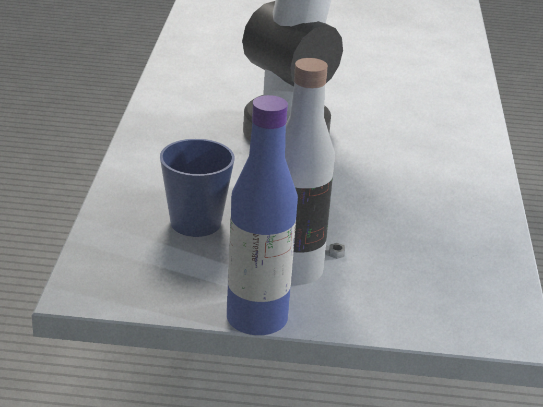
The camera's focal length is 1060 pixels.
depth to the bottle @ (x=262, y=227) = 93.7 centimetres
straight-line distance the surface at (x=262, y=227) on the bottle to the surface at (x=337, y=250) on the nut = 19.6 centimetres
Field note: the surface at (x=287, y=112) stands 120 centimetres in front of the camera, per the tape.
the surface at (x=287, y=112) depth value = 120 centimetres
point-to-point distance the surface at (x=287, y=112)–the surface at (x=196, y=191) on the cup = 22.4 centimetres
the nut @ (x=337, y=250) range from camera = 103.4 centimetres
